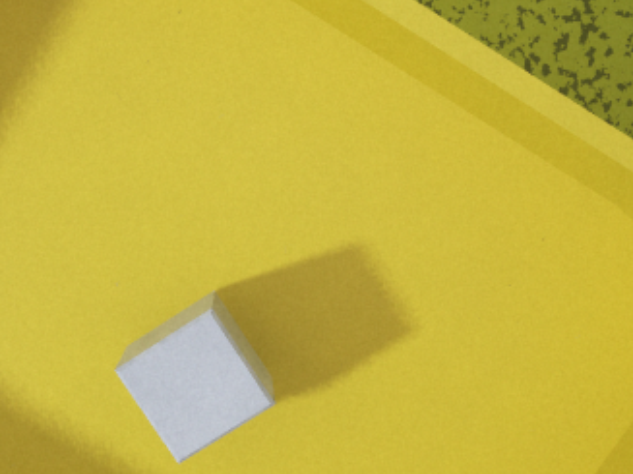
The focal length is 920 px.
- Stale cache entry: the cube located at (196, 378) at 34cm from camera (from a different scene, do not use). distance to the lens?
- 24.4cm
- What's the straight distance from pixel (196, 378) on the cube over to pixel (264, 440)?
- 4.6cm
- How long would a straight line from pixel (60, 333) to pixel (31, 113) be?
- 6.6cm
